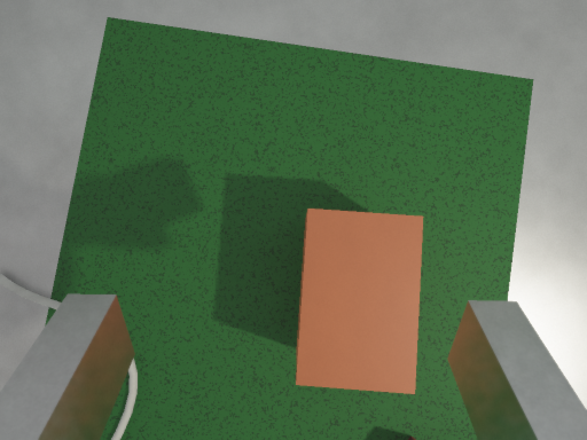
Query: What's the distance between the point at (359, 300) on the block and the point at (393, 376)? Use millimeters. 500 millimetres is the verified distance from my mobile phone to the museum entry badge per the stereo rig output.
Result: Somewhere around 37 millimetres.
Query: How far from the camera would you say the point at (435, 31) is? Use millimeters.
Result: Depth: 258 millimetres.
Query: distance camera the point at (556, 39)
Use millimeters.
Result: The camera is 257 millimetres from the point at (556, 39).
